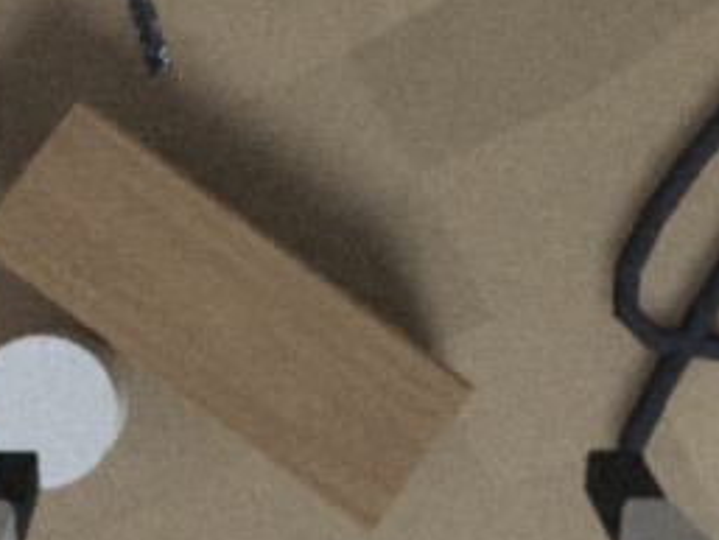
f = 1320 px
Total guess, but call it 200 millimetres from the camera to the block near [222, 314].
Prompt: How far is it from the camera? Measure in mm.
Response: 264 millimetres

